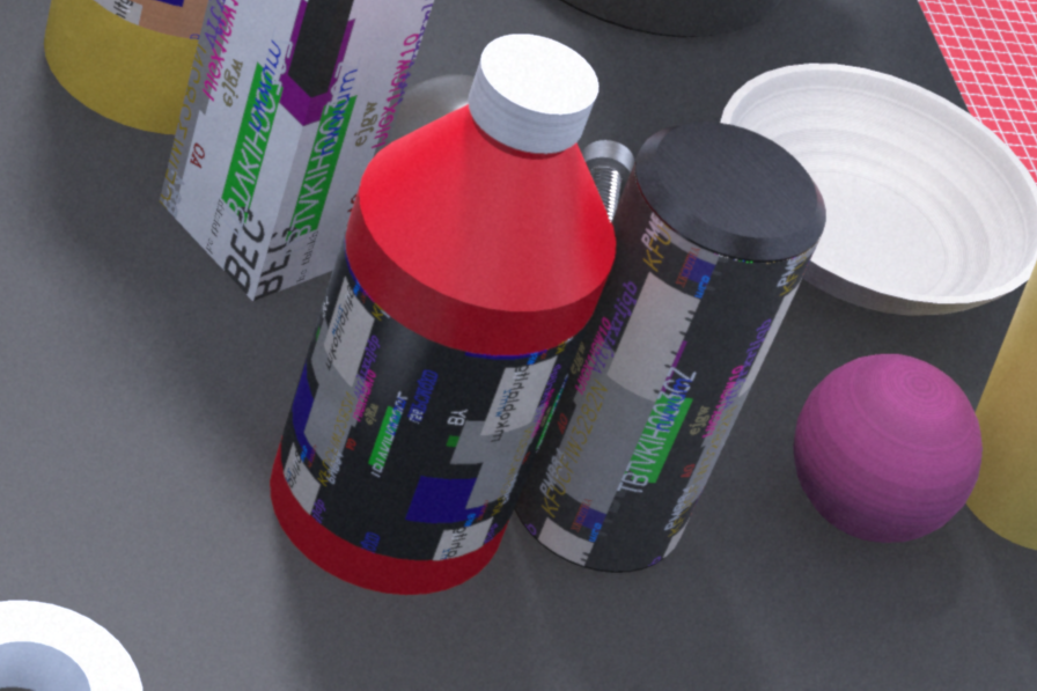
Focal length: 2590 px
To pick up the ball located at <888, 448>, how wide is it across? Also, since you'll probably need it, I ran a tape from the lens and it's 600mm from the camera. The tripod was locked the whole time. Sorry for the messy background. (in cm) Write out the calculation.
Depth = 60.0 cm (your figure)
Edge pixels: (821, 382), (954, 514)
Size in the image = √((954 − 821)² + (514 − 382)²) = 187 px
Real size = depth × size in the image ÷ focal length = 60.0 × 187 ÷ 2590 = 4.3 cm
